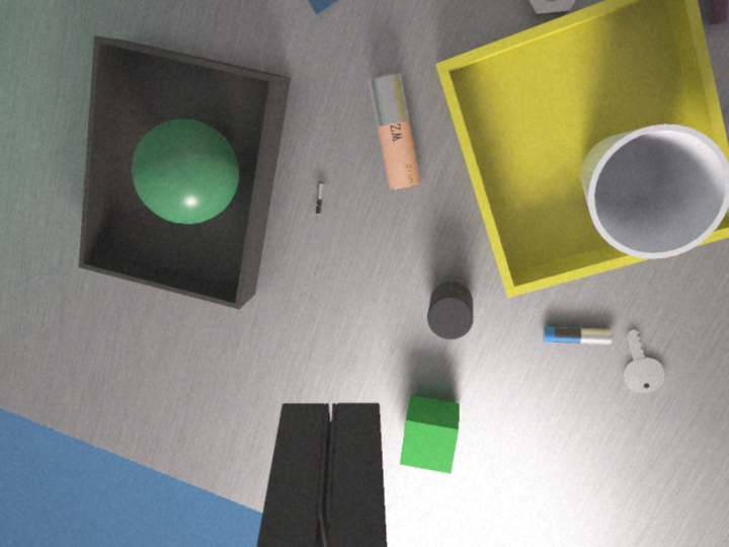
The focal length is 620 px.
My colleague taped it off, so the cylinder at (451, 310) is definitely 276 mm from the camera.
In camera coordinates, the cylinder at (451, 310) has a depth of 276 mm.
